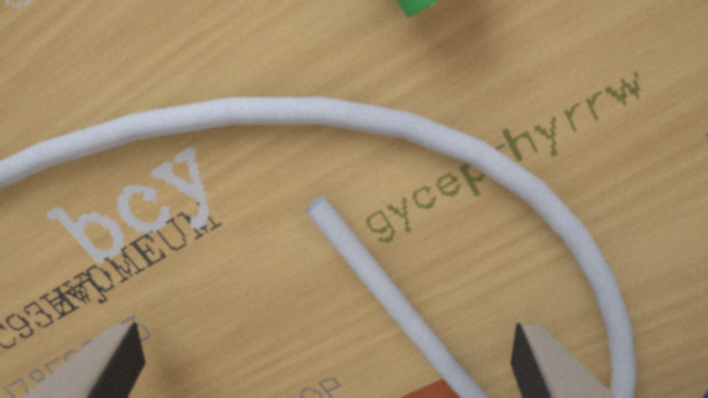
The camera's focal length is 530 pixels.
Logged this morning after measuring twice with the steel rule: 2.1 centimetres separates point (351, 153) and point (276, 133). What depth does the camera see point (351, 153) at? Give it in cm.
14.5 centimetres.
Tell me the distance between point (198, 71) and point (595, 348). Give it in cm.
14.3 centimetres.
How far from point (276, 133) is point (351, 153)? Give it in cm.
2.1 centimetres.
